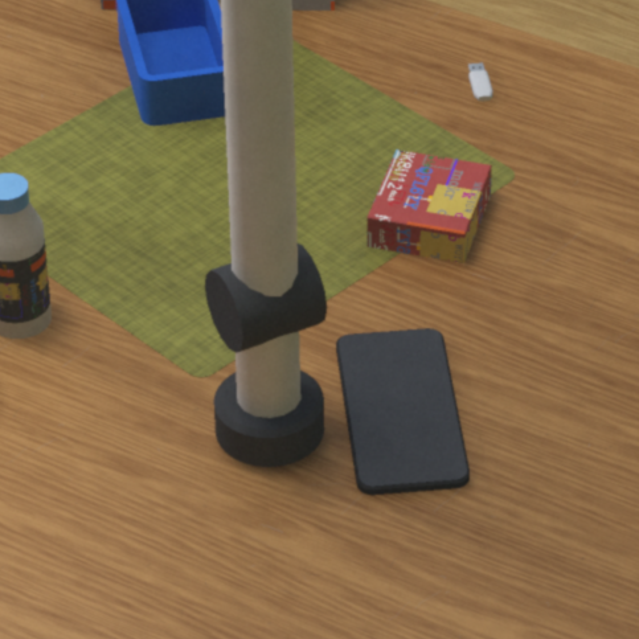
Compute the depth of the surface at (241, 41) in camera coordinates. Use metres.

1.79

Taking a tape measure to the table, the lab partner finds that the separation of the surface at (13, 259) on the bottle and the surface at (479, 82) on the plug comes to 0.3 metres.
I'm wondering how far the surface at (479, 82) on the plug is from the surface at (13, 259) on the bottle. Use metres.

0.3

